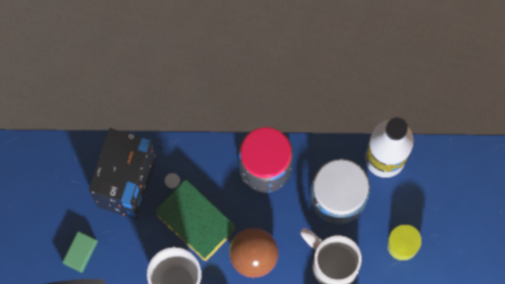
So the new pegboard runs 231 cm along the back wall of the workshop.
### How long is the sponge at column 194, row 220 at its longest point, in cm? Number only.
10

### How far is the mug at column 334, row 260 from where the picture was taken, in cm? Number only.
286

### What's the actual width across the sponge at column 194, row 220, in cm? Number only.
7

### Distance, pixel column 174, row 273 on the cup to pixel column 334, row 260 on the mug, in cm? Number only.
24

